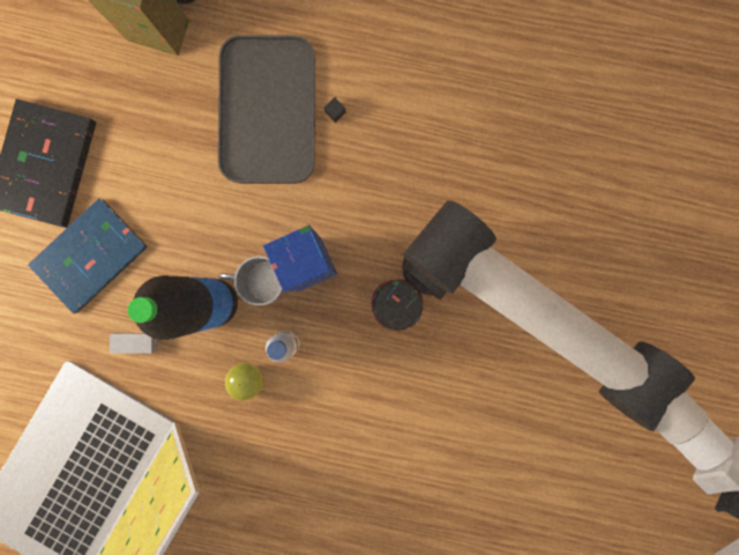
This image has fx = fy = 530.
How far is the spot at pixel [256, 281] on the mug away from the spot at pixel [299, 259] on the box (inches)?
~9.1 inches
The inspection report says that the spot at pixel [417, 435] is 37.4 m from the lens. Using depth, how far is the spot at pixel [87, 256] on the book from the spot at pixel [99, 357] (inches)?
~7.2 inches
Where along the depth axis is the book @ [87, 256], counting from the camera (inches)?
~37 inches
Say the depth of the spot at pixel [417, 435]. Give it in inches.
Roughly 37.4 inches. The 37.4 m figure must have the wrong number or unit.
